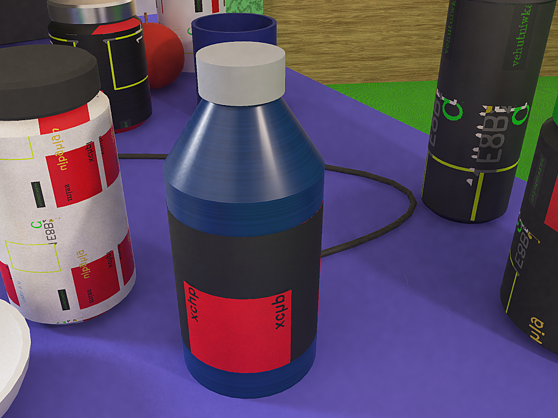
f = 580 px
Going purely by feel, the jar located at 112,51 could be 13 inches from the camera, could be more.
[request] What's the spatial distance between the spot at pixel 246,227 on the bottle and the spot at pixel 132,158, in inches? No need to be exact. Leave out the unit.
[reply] 10
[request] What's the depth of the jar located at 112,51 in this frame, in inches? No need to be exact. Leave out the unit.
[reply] 17
